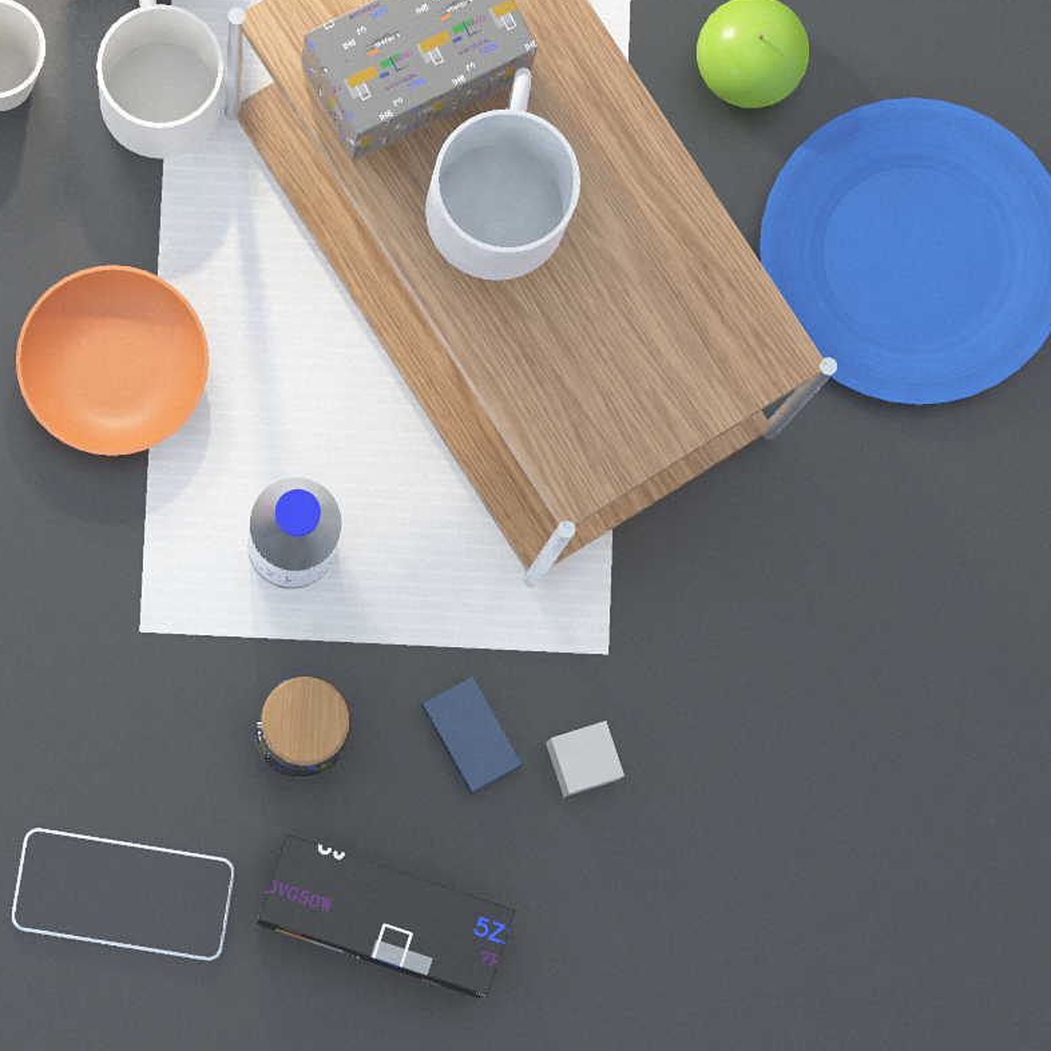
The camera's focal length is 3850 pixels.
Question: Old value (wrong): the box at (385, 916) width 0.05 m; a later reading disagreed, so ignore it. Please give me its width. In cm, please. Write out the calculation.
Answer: Distance: about 255.9 cm
Endpoints: (371, 962), (401, 872)
Apparent span = sqrt((401 - 371)^2 + (962 - 872)^2) = 95 px
Actual span = distance * apparent span / focal length = 255.9 * 95 / 3850 = 6.3 cm
